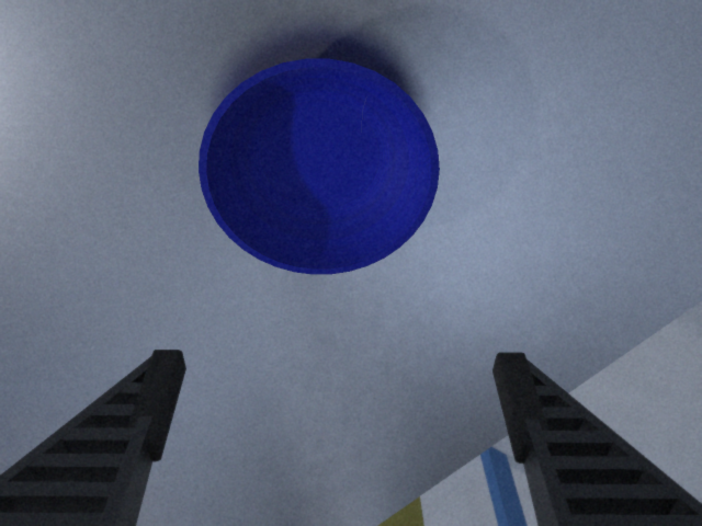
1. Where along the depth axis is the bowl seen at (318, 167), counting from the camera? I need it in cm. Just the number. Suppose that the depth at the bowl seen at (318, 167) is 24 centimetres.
24
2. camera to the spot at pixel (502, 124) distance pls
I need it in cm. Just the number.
23.6
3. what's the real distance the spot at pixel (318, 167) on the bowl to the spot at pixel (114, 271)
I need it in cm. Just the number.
11
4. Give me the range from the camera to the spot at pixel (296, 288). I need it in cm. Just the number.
28.2
